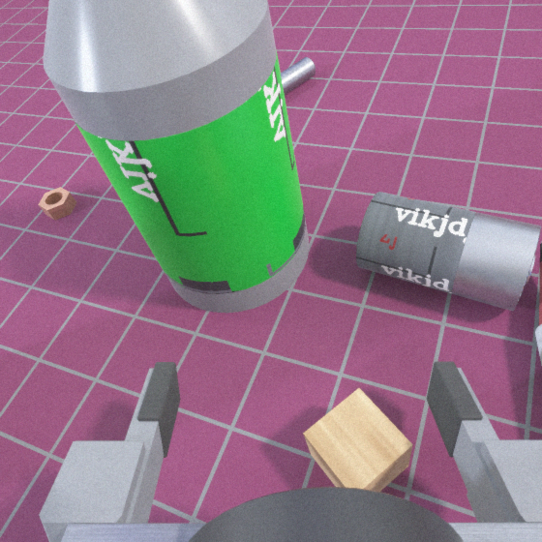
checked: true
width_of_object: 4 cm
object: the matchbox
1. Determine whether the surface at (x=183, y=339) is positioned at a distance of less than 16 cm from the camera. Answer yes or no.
No.
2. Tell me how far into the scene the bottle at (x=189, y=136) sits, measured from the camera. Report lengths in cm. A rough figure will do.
13
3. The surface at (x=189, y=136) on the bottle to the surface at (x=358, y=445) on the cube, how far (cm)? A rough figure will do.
10
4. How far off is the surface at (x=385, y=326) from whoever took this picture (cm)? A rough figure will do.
19
